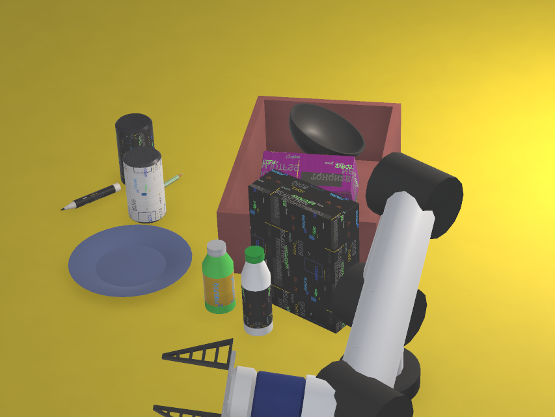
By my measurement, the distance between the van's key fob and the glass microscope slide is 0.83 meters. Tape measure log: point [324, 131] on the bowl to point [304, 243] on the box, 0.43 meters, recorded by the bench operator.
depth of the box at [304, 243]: 2.44 meters
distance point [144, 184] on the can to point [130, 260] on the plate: 0.14 meters
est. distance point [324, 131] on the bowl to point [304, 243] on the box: 0.43 meters
